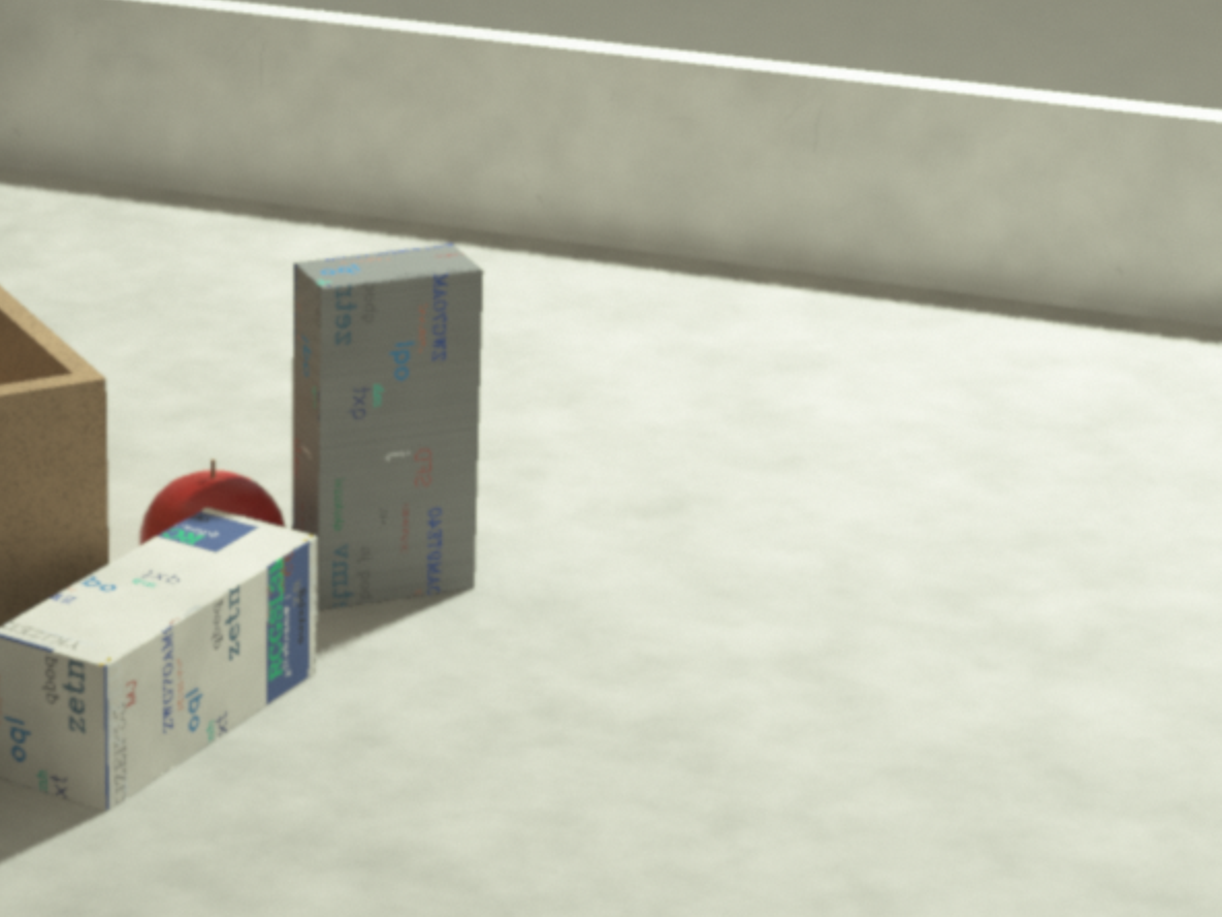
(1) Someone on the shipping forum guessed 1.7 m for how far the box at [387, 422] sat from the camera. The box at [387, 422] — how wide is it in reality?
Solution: About 0.1 m
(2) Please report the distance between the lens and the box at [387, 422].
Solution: About 2.05 m
